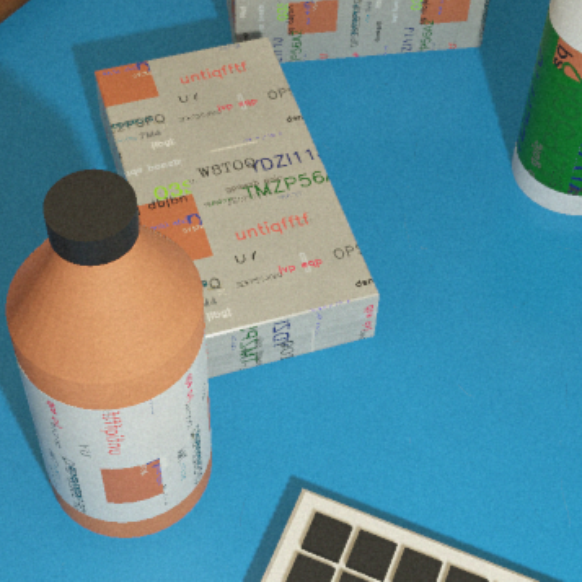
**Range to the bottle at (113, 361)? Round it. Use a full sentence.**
The depth of the bottle at (113, 361) is 42 centimetres.

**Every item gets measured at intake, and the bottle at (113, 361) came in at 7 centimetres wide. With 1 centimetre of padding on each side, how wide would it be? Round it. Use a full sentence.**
That comes to 9 centimetres.

